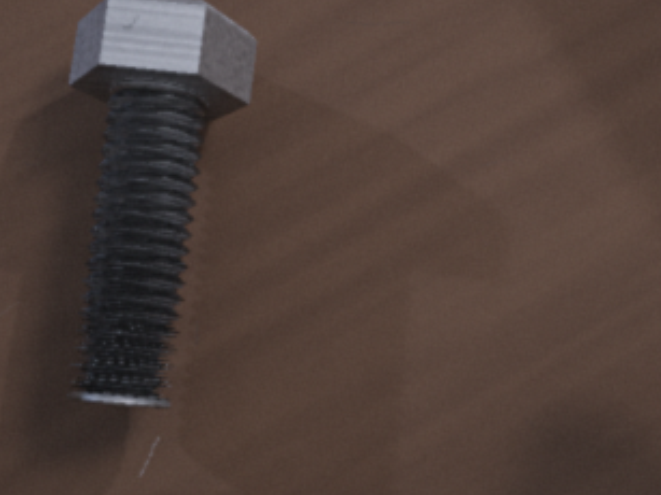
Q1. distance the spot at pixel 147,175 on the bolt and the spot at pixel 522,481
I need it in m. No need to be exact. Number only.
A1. 0.06

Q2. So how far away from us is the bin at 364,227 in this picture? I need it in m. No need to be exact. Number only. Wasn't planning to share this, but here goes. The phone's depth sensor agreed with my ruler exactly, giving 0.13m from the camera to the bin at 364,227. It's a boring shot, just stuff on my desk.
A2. 0.13

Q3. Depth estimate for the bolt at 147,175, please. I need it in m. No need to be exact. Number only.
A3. 0.11

